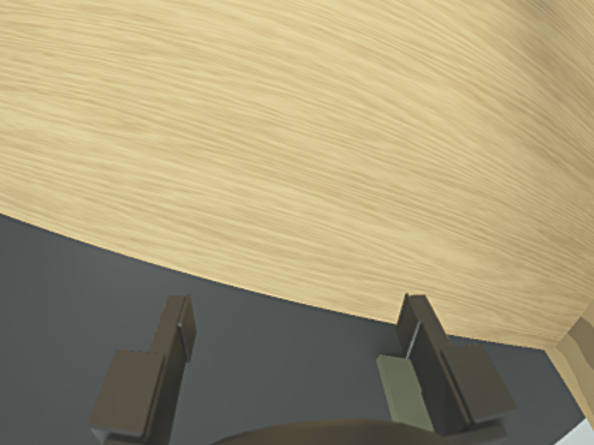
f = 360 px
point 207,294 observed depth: 1.447m
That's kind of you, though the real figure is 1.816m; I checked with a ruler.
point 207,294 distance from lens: 1.816m
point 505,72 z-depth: 0.36m
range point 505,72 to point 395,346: 2.038m
